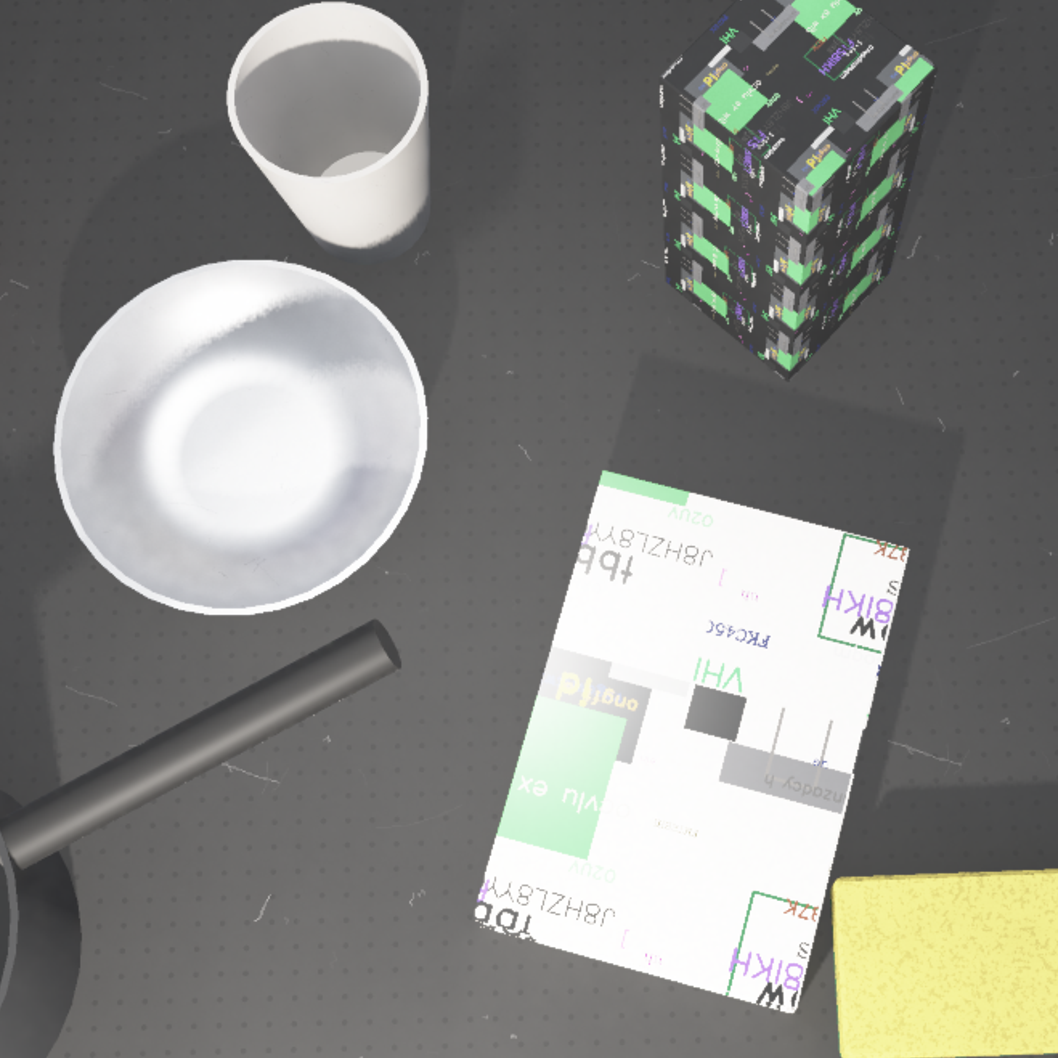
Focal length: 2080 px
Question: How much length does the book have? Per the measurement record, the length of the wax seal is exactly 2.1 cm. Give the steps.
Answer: Distance ≈ 86.9 cm
Edge pixels: (632, 969), (759, 511)
Size in pixels = √((759 - 632)² + (969 - 511)²) = 475 px
Physical size = distance · size in pixels / focal length = 86.9 · 475 / 2080 = 19.8 cm
